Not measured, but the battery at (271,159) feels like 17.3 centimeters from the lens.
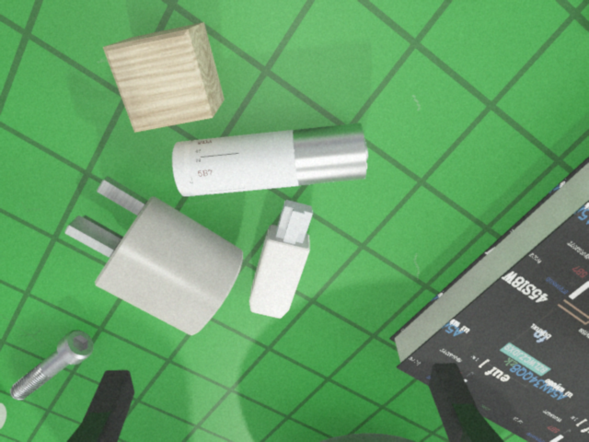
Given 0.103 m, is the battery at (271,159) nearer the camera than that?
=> No
